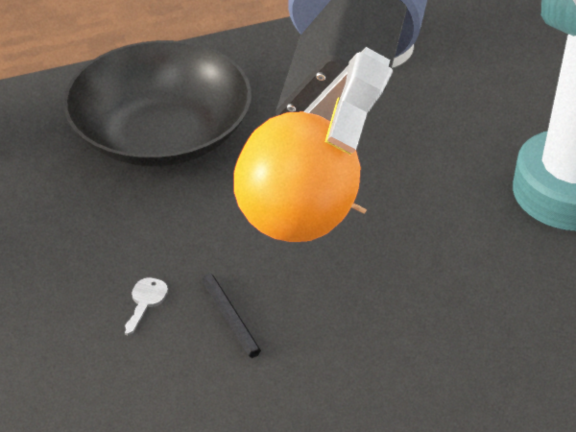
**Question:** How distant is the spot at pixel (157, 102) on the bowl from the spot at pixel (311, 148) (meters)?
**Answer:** 0.445

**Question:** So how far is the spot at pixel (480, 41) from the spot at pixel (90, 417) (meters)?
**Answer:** 0.512

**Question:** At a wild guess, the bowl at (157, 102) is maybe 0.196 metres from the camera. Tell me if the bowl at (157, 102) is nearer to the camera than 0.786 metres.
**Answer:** no

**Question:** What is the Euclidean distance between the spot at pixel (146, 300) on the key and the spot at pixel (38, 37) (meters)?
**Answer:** 1.857

